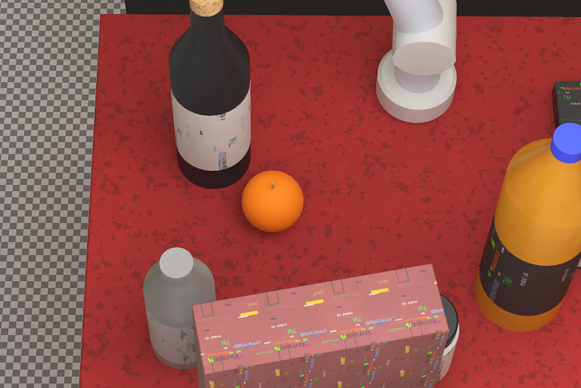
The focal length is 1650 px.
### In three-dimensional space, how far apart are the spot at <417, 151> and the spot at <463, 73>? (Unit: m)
0.11 m.

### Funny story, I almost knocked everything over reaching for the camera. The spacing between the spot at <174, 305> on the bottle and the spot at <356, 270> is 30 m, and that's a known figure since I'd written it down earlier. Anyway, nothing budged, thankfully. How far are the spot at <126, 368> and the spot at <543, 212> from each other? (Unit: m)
0.45 m.

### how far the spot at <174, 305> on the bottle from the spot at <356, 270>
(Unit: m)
30 m can't be right. It looks like about 0.24 m.

